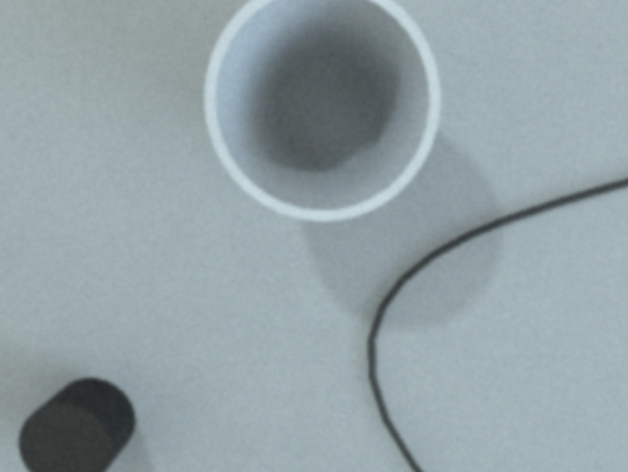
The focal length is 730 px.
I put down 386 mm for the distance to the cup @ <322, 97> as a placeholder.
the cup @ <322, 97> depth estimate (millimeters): 278
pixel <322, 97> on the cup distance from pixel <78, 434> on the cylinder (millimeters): 156
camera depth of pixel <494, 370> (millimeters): 290
